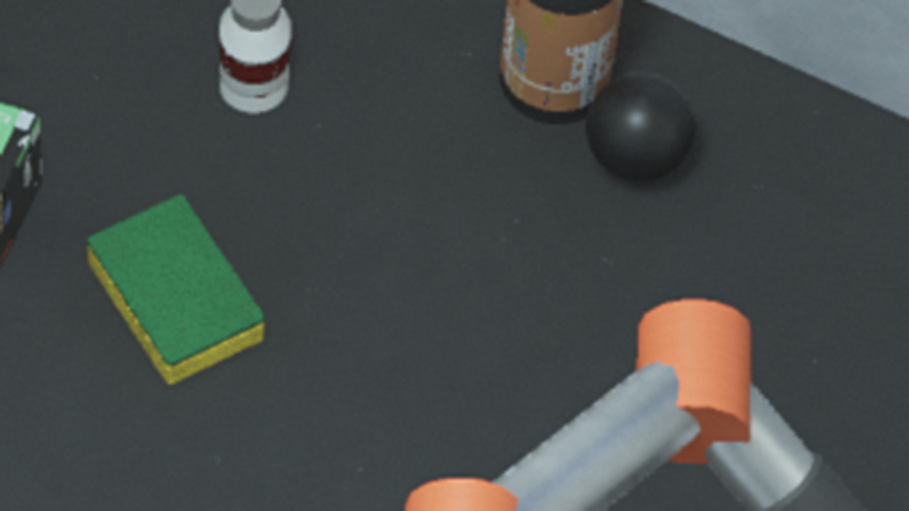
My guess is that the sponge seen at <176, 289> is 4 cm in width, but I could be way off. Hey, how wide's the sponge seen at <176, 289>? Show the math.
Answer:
Distance ≈ 264.4 cm
Edge pixels: (128, 319), (224, 257)
Size in pixels = √((224 − 128)² + (319 − 257)²) = 114 px
Focal length ≈ 4440 px
Real size = distance × size in pixels ÷ focal length = 264.4 × 114 ÷ 4440 = 6.8 cm
